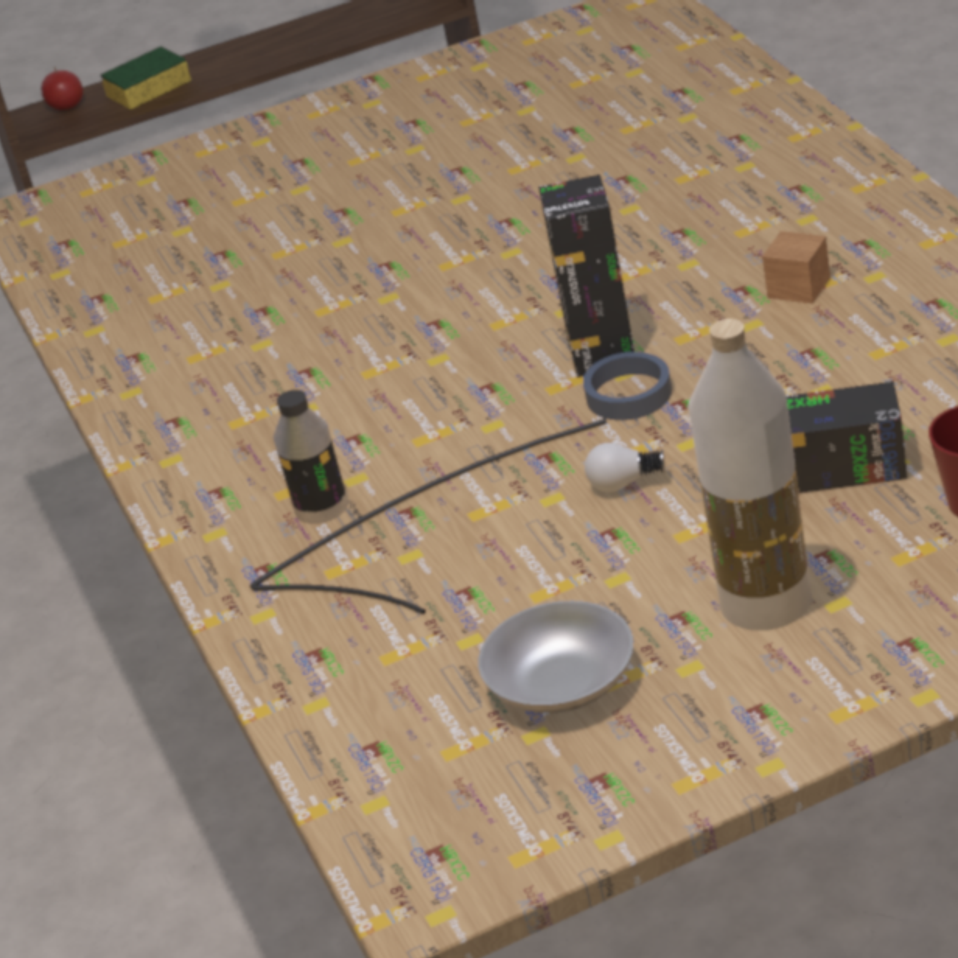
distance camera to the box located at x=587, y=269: 257 centimeters
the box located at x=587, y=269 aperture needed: 7 centimeters
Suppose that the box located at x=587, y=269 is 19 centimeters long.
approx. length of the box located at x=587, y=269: 19 centimeters
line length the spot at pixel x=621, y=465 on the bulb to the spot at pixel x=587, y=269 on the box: 24 centimeters
